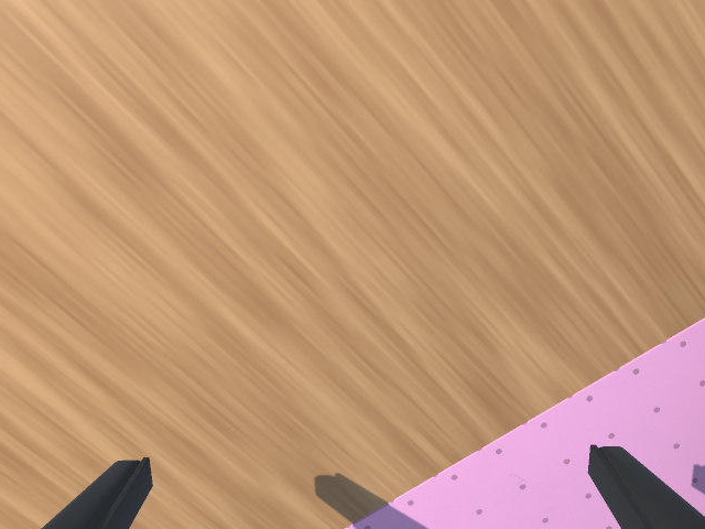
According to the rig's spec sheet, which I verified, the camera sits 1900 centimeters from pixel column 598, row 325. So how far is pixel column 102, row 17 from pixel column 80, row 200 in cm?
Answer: 3.8 centimeters
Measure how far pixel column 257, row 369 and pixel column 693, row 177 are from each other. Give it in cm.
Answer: 11.4 centimeters
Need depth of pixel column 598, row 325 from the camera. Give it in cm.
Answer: 1900 centimeters can't be right. It looks like about 14.6 centimeters.
